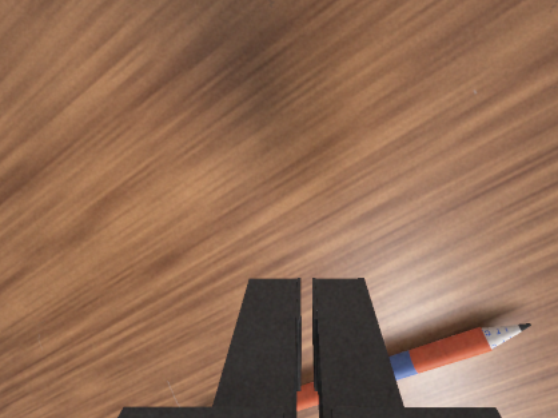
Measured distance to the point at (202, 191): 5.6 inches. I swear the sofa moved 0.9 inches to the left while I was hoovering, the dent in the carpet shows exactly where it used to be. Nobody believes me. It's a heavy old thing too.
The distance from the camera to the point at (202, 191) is 5.6 inches.
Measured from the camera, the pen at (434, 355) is 5.9 inches away.
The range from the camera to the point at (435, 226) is 5.3 inches.
